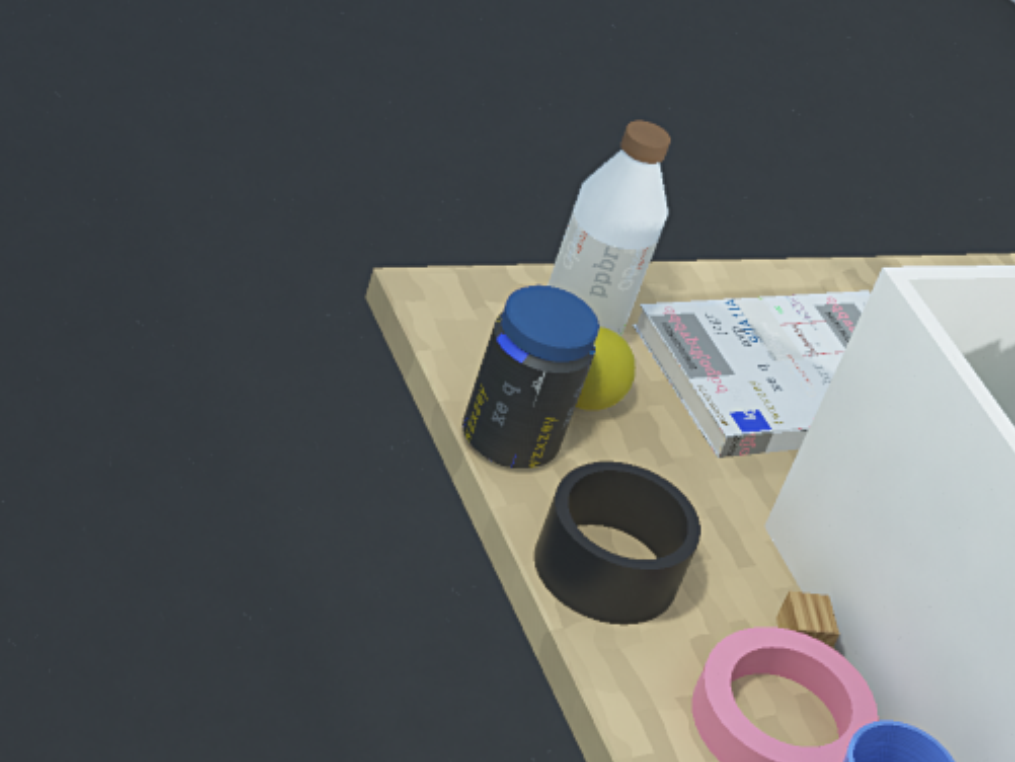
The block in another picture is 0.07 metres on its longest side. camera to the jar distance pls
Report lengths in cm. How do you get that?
Physical span ≈ 11.8 cm
Endpoints: (502, 465), (560, 290)
Span in the image = √((560 - 502)² + (465 - 290)²) = 184 px
Focal length ≈ 2070 px
Distance = focal length · physical span / span in the image = 2070 · 11.8 / 184 = 132.8 cm
